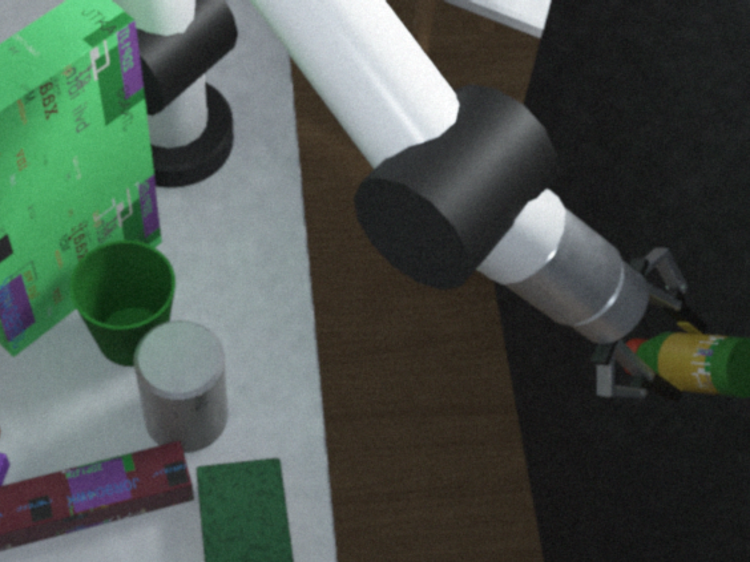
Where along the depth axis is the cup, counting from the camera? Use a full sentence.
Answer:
The cup is at a depth of 1.181 metres.
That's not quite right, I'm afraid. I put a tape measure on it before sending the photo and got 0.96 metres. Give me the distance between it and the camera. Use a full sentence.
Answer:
The distance between the lens and the cup is 0.96 metres.
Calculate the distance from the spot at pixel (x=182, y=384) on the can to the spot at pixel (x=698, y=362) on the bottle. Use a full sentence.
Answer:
Going straight from the spot at pixel (x=182, y=384) on the can to the spot at pixel (x=698, y=362) on the bottle covers 0.326 metres.
